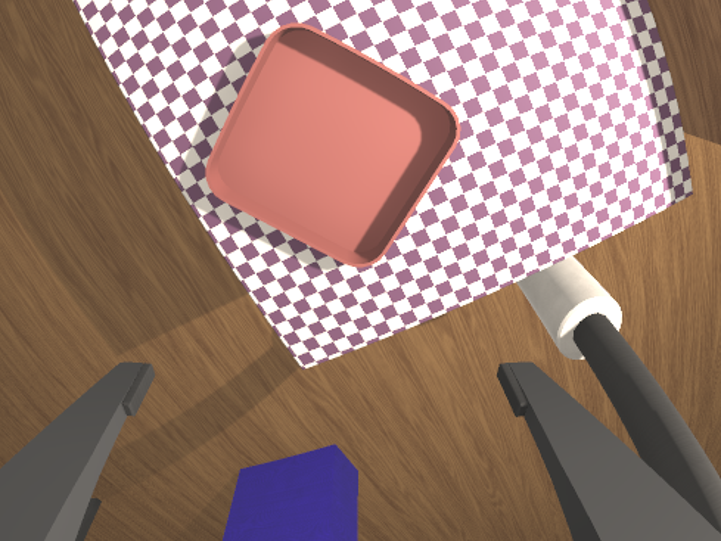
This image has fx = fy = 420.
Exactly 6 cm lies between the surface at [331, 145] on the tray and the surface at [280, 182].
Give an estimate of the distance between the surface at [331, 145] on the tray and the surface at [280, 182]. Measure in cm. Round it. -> 6
